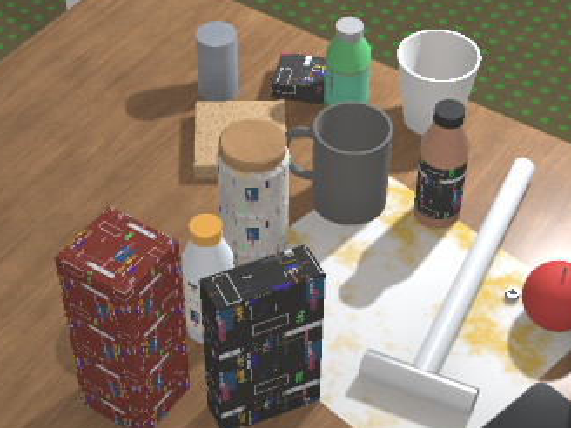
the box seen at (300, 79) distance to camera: 59 in
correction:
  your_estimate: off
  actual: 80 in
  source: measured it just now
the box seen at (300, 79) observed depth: 80 in
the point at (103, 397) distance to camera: 63 in
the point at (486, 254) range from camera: 70 in
